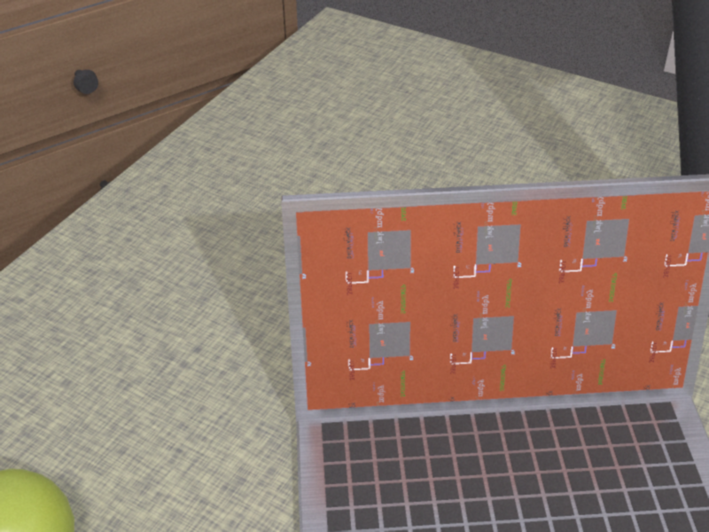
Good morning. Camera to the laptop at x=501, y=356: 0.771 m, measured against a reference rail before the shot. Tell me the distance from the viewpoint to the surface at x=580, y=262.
0.731 m
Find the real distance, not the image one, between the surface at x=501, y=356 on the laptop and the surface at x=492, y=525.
0.13 m
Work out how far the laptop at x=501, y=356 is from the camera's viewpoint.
0.771 m
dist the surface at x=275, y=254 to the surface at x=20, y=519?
0.381 m
